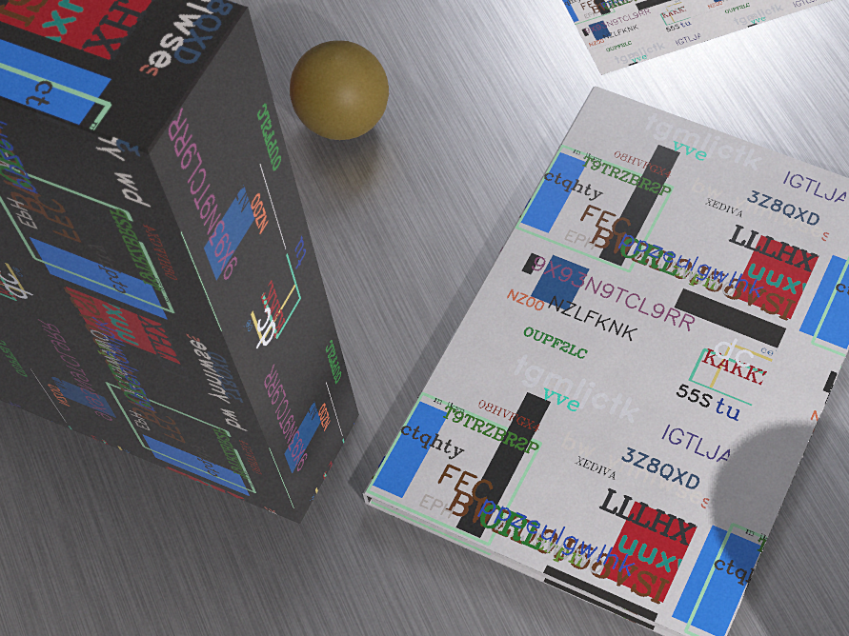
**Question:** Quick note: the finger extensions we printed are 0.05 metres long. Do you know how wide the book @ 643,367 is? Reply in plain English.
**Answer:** My estimate is 0.167 metres.

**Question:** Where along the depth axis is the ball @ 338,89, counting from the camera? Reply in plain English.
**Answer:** Looks like 0.736 metres.

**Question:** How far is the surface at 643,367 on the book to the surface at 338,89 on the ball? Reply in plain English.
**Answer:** approx 0.199 metres

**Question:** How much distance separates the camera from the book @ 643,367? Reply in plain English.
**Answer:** Estimated at 0.698 metres.

